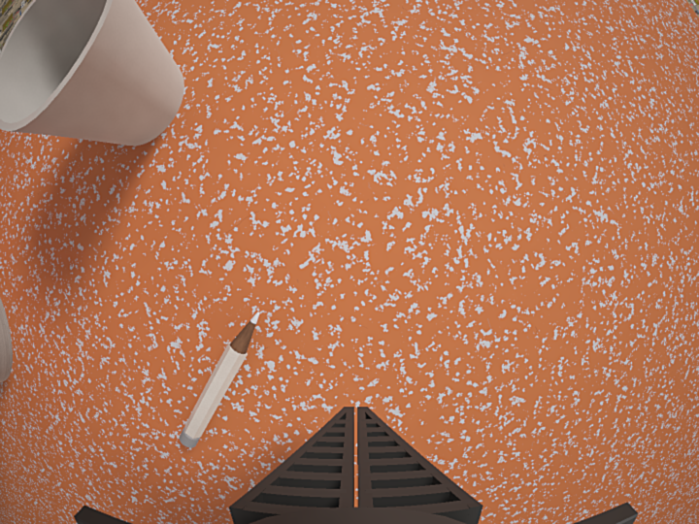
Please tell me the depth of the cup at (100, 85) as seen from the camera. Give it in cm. 8.5 cm
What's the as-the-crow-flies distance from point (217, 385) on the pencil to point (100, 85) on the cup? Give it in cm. 13.5 cm
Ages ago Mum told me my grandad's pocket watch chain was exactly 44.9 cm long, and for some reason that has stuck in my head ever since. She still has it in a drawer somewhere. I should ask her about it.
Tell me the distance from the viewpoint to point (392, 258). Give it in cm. 14.8 cm
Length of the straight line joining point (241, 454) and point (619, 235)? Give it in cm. 23.5 cm
